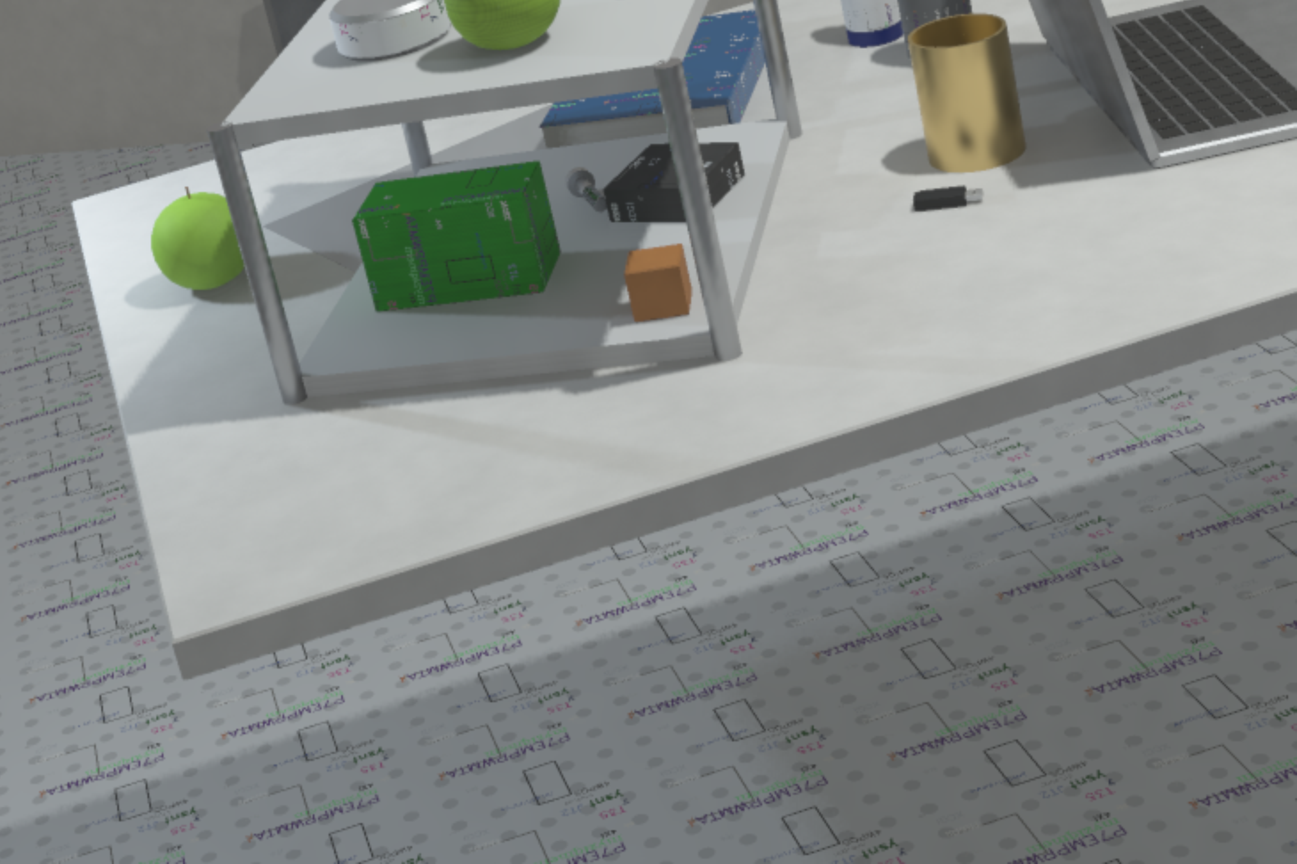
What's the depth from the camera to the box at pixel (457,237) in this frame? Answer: 1.81 m
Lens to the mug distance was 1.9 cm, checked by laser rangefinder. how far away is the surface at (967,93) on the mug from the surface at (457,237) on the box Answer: 0.4 m
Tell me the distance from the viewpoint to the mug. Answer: It looks closer to 1.85 m, so I'd double-check that 1.9 cm.
